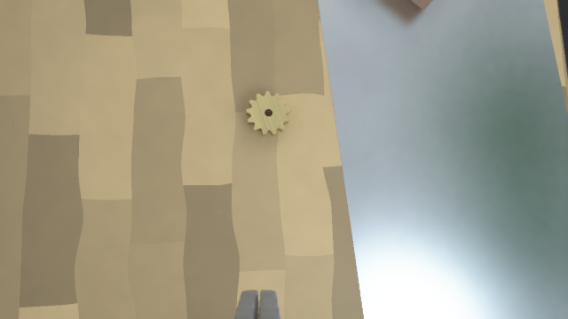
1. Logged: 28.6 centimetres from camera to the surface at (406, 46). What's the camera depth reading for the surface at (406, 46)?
The stated value is 28.6 centimetres.
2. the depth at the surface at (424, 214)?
Depth: 27.2 centimetres.
